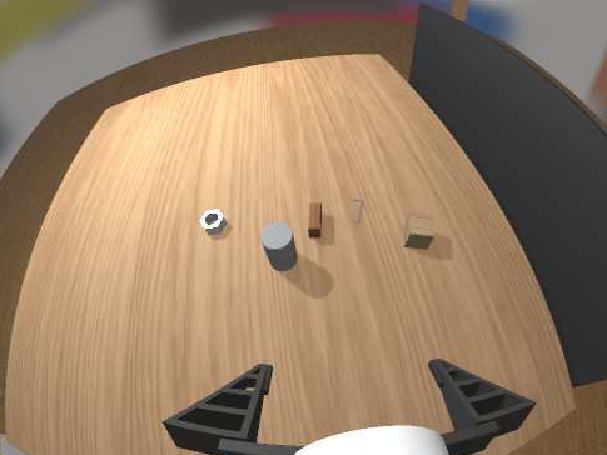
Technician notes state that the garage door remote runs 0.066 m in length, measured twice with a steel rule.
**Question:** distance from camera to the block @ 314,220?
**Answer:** 0.423 m

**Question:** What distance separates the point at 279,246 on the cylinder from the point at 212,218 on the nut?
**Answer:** 0.177 m

